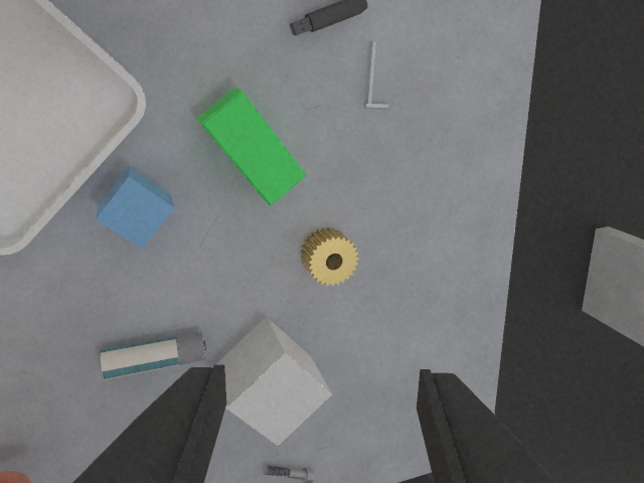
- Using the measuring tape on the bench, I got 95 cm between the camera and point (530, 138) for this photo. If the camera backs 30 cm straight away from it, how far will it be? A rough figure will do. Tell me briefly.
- That comes to 125 cm.
